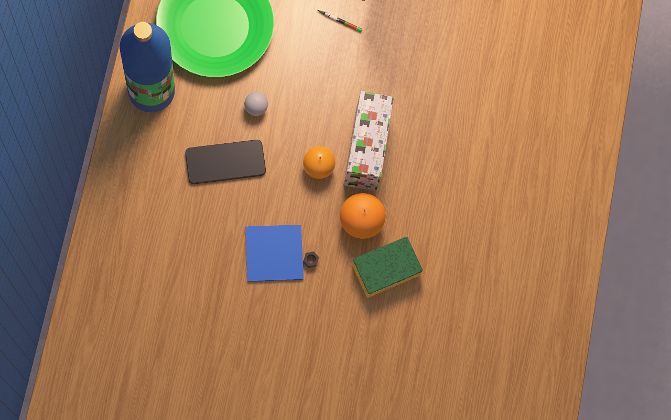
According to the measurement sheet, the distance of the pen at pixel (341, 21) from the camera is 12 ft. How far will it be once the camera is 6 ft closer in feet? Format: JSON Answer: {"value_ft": 6}
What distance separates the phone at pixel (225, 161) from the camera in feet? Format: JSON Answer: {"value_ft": 11.7}
